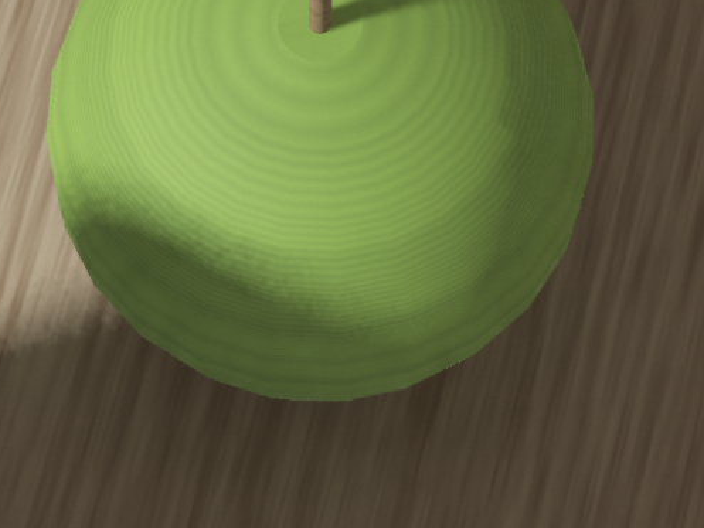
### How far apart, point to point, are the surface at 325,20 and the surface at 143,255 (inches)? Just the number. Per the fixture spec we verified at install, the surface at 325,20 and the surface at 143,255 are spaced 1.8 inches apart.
1.8

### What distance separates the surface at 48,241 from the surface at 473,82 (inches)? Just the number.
4

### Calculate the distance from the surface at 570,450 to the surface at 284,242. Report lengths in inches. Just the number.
3.3

